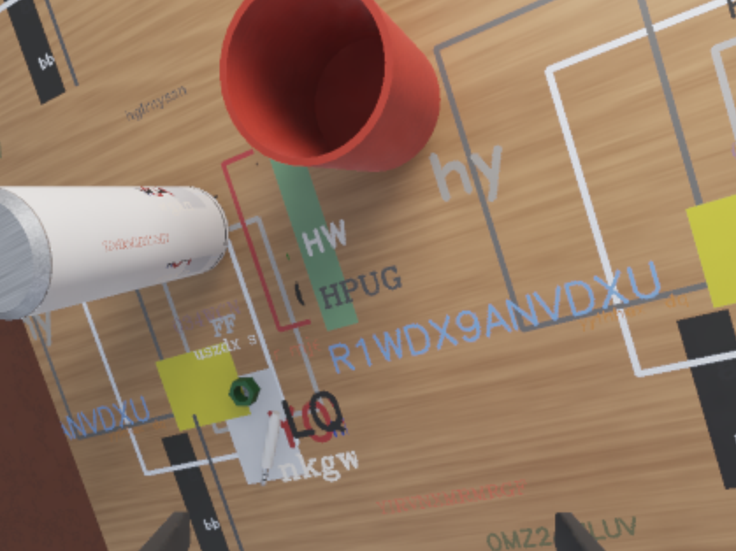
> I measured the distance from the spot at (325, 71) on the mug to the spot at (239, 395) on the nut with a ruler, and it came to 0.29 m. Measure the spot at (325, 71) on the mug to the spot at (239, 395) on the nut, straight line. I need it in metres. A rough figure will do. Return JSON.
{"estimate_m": 0.29}
